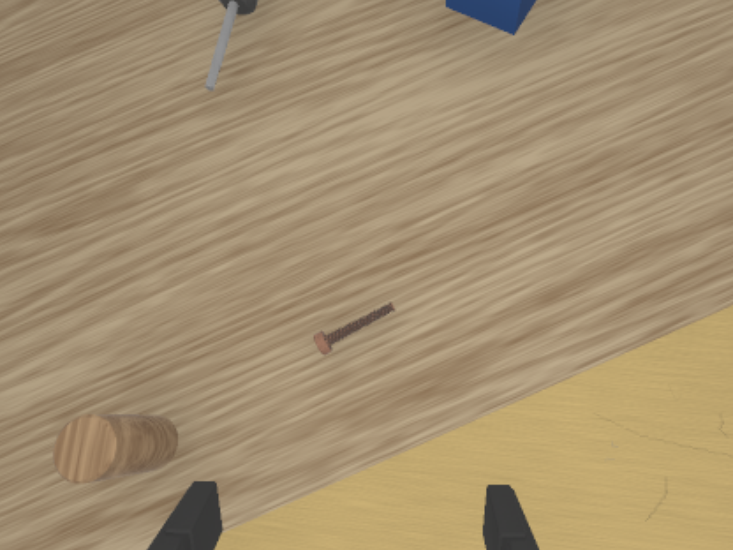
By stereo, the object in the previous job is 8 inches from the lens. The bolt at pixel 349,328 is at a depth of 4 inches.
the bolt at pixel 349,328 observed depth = 4 inches.
